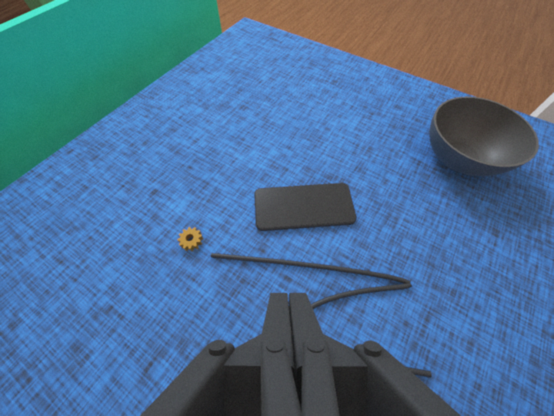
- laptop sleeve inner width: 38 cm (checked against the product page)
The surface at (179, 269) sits 34.5 cm from the camera.
